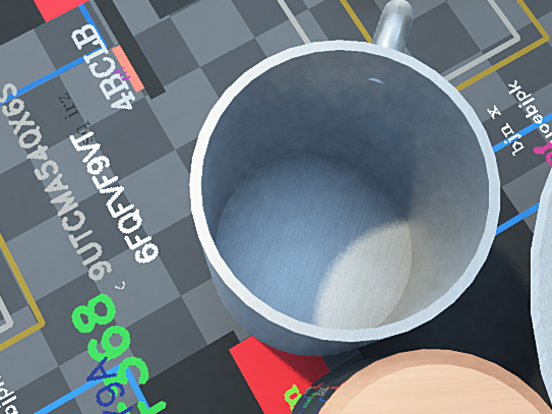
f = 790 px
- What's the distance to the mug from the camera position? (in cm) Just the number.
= 32.7
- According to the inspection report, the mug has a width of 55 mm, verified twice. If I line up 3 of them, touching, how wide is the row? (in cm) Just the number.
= 16.5
